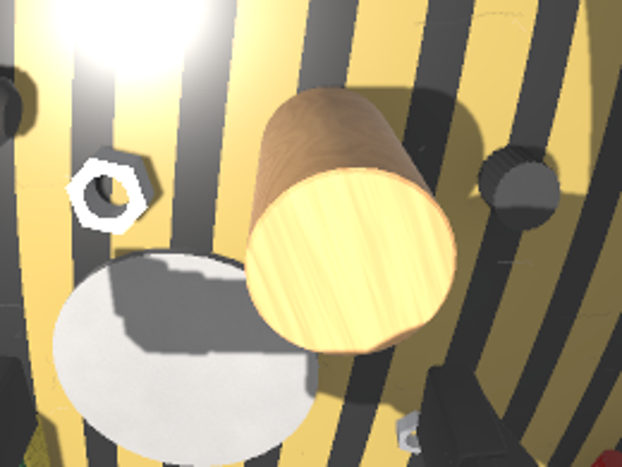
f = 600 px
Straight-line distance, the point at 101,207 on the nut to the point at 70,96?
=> Looks like 3.1 cm.
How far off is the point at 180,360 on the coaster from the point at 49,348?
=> That's roughly 4.5 cm.
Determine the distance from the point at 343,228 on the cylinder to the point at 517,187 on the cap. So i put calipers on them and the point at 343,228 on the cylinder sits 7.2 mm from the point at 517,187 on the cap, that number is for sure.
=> It looks closer to 7.2 cm, so I'd double-check that 7.2 mm.
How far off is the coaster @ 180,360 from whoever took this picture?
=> Estimated at 17.6 cm.
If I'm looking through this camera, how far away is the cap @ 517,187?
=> 14.5 cm from the camera.
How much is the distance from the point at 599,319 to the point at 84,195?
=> I get 16.3 cm.
